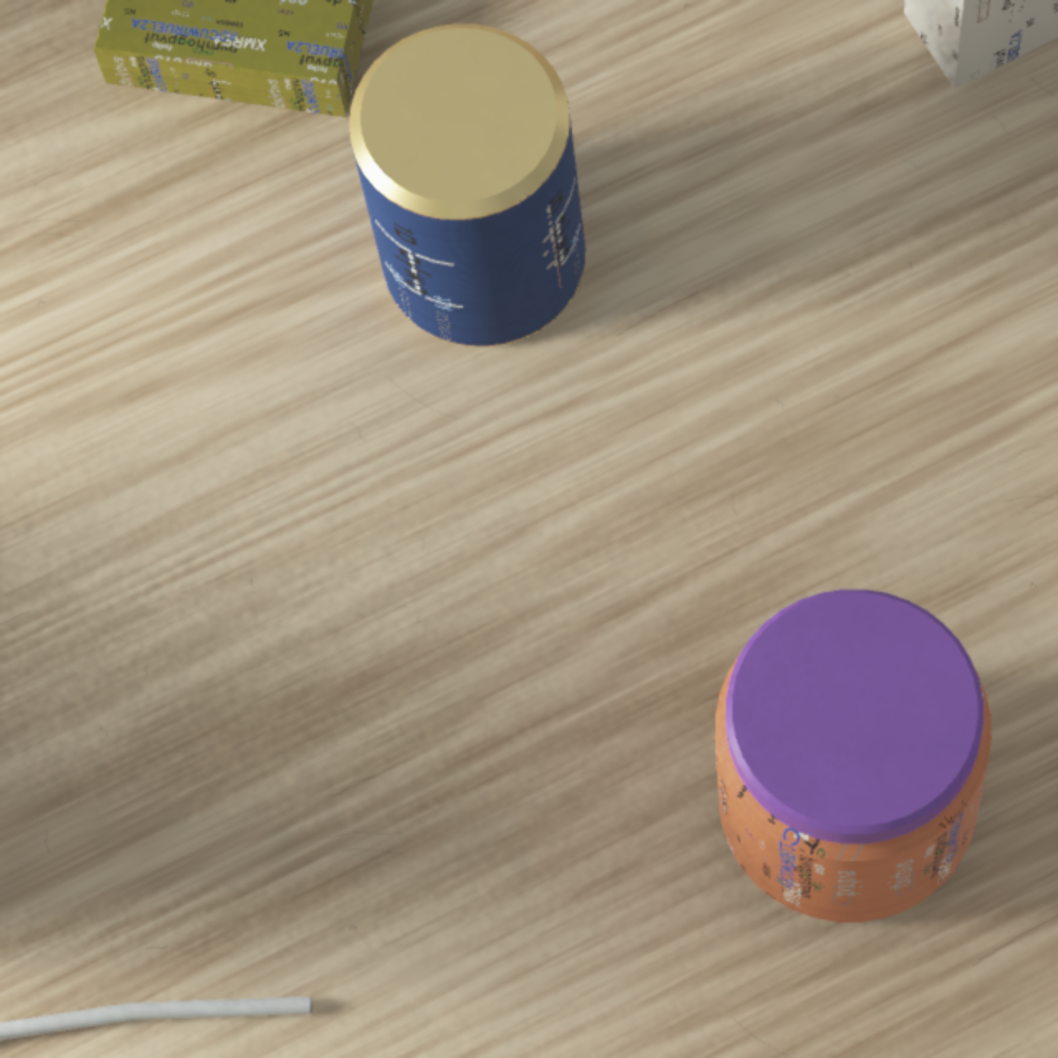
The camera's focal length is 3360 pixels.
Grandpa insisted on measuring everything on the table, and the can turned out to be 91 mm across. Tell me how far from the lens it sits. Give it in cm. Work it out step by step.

Real span ≈ 9.1 cm (as stated)
Edges: (366, 198), (576, 172)
Span in pixels = √((576 − 366)² + (198 − 172)²) = 212 px
Distance = focal length × real span ÷ span in pixels = 3360 × 9.1 ÷ 212 = 144.2 cm
